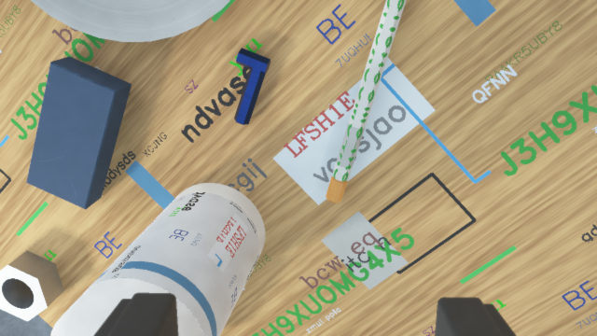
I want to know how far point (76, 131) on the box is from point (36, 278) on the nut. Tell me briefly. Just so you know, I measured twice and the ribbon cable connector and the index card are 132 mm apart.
Close to 114 mm.
